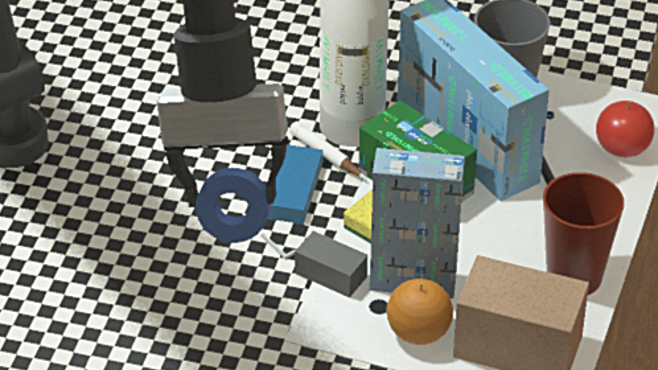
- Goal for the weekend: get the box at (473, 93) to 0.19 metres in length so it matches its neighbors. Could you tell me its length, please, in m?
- 0.23 metres
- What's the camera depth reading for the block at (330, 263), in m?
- 2.24 metres
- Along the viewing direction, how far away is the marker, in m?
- 2.4 metres
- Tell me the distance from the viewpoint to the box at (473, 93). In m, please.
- 2.32 metres
